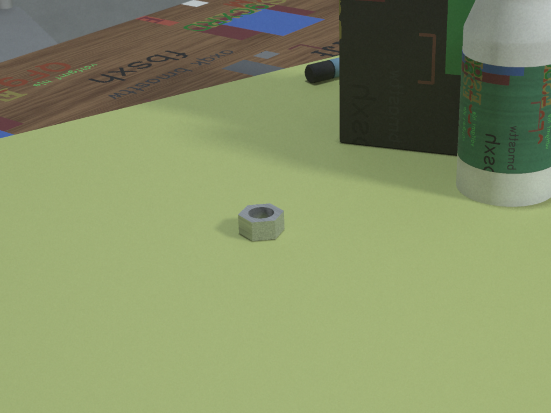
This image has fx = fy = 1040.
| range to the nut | 41 cm |
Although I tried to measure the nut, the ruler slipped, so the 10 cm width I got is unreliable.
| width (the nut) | 2 cm |
